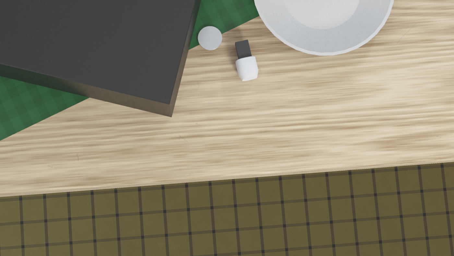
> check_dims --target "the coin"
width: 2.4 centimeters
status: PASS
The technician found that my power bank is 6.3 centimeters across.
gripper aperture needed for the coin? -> 2.4 centimeters
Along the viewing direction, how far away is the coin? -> about 91.4 centimeters
